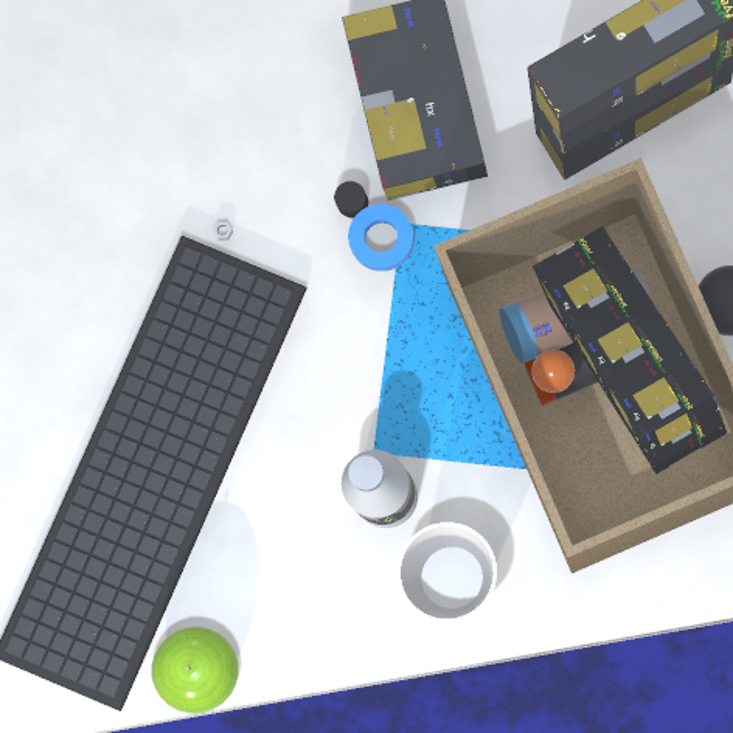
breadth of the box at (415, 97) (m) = 0.1
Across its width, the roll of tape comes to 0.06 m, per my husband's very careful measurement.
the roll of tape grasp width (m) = 0.06
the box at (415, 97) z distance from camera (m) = 2.82
